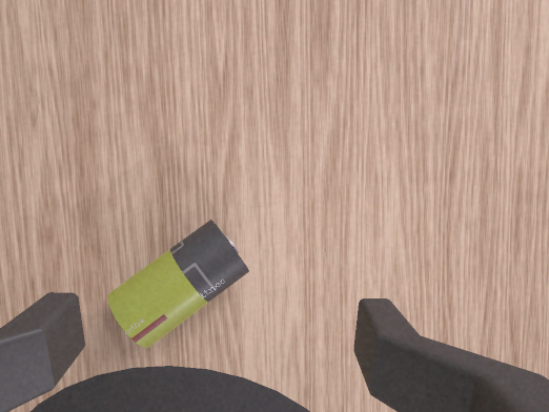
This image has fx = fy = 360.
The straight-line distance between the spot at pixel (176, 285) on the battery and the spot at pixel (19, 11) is 14.8cm.
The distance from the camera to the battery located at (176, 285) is 16.3cm.
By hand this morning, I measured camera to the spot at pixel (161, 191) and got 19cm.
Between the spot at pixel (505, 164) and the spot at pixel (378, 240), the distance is 10.2cm.
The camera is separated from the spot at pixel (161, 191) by 19cm.
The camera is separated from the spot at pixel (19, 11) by 16.8cm.
